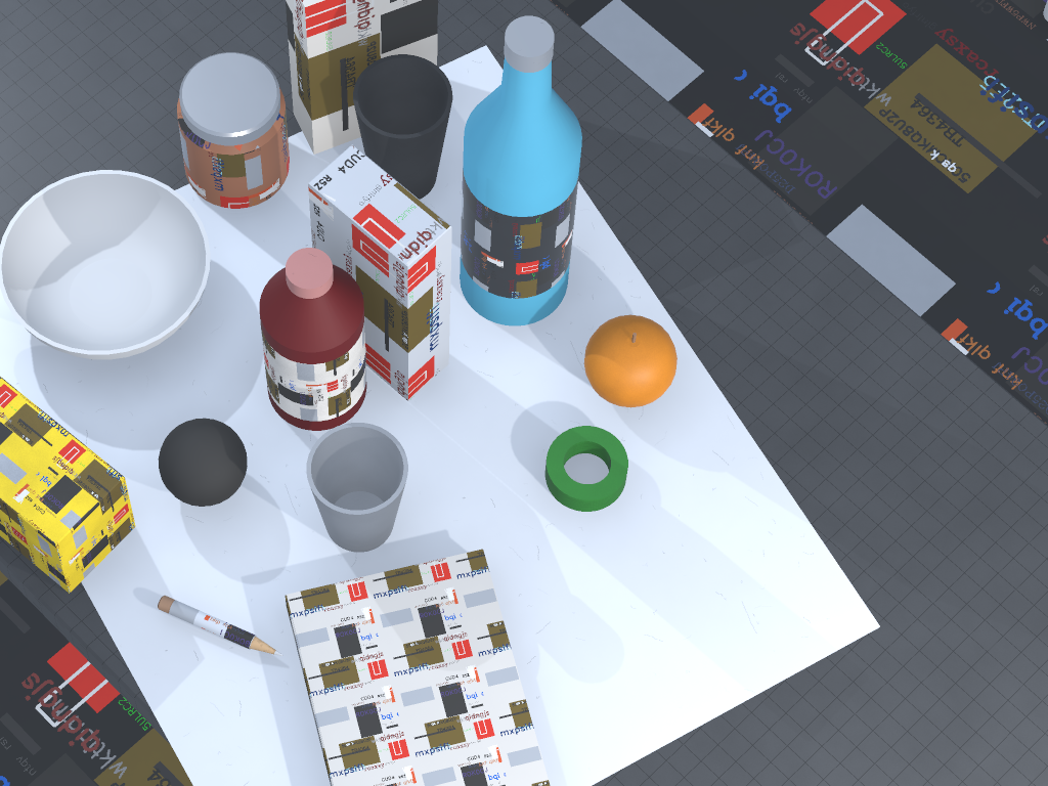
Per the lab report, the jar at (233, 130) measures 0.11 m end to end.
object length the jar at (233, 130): 0.11 m
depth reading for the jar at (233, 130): 1.83 m
